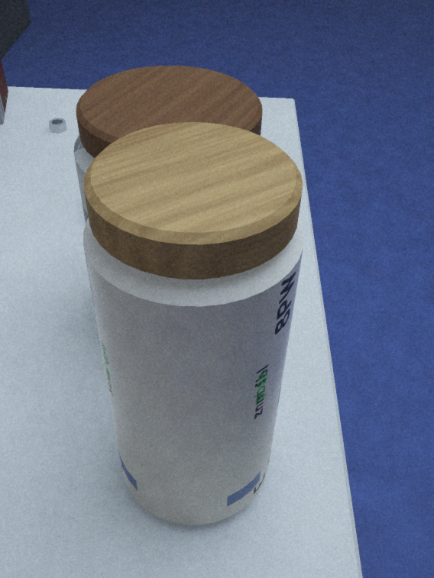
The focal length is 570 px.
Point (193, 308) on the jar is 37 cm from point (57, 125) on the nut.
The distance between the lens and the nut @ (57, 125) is 47 cm.
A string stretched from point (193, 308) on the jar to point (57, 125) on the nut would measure 37 cm.
